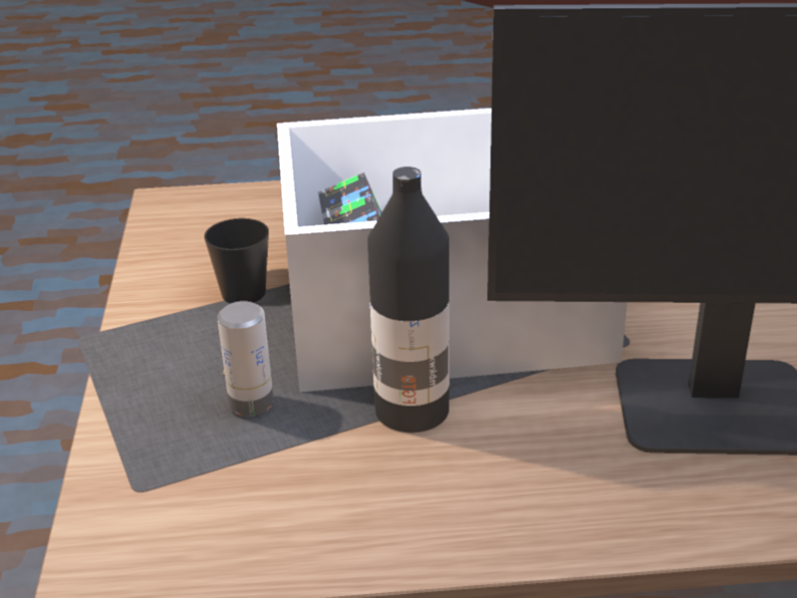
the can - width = 5 cm
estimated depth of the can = 128 cm
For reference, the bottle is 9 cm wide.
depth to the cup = 157 cm
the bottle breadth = 9 cm
